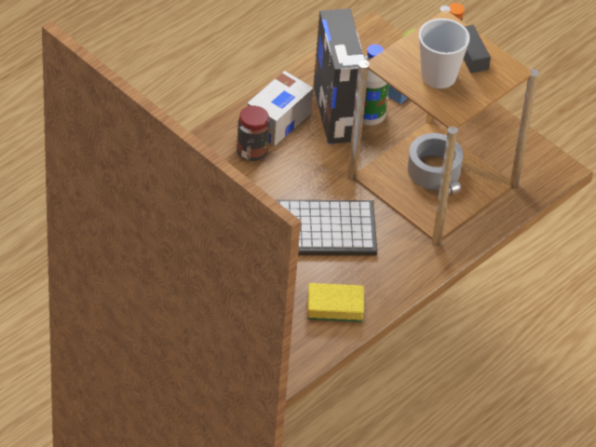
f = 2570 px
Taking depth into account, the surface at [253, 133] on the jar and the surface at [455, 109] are 0.44m apart.
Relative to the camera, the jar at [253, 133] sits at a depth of 4.87m.
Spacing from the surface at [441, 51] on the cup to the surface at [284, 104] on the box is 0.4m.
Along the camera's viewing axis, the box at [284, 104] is 5m out.
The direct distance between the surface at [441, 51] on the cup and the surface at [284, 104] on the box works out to 0.4m.
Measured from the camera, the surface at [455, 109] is 4.69m away.
